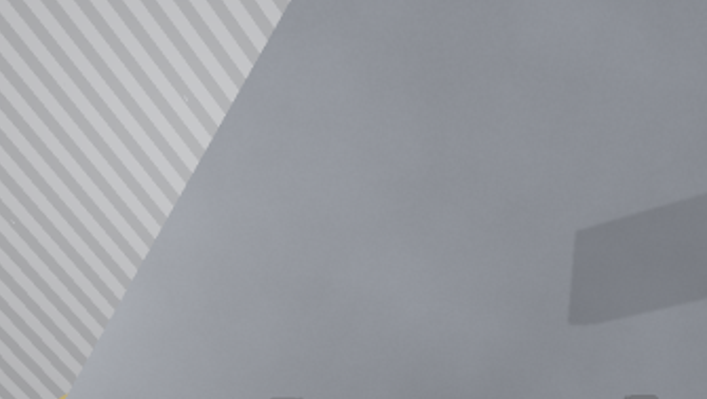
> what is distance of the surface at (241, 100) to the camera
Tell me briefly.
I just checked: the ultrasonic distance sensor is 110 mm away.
The depth is 162 mm.
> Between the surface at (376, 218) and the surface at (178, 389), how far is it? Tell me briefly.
Straight line: 70 mm.
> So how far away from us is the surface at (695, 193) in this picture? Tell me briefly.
149 mm or so.
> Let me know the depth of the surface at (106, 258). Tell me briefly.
I'd say 894 mm.
